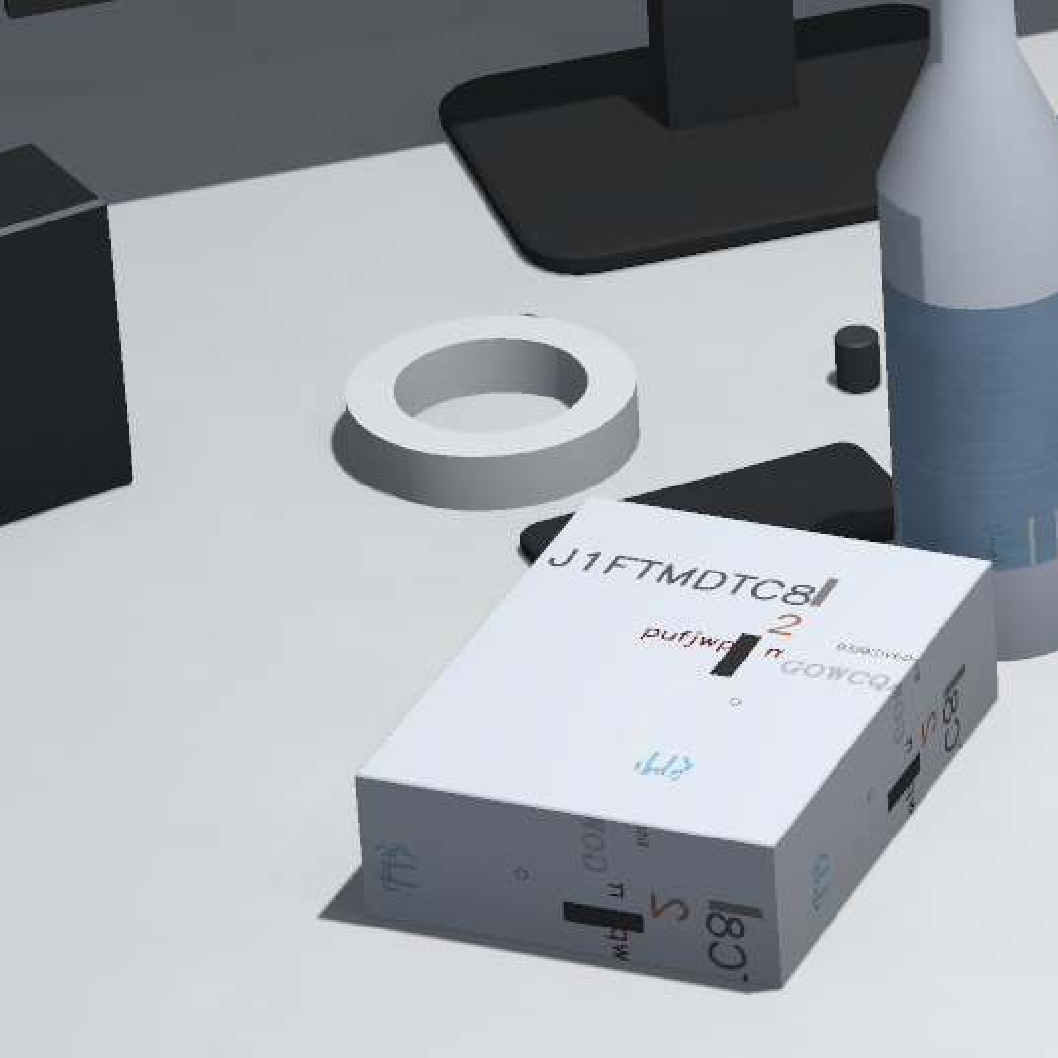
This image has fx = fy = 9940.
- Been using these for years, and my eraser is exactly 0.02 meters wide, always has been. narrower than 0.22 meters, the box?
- Yes.
